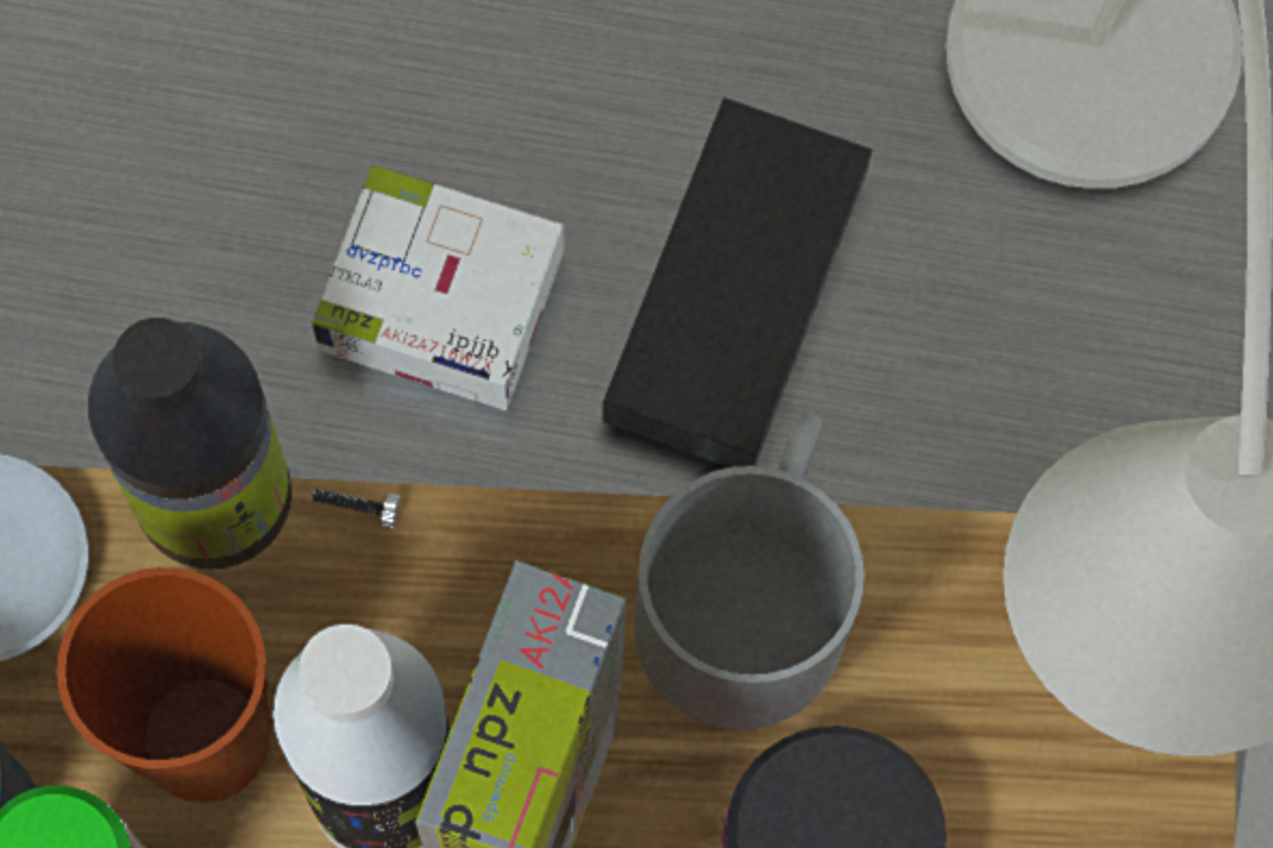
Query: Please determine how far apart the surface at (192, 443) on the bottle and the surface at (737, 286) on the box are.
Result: 246 millimeters.
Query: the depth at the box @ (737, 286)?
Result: 1057 millimeters.
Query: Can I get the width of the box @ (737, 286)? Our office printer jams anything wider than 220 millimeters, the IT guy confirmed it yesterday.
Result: 65 millimeters.
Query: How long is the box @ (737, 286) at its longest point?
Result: 145 millimeters.
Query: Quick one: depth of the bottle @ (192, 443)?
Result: 941 millimeters.
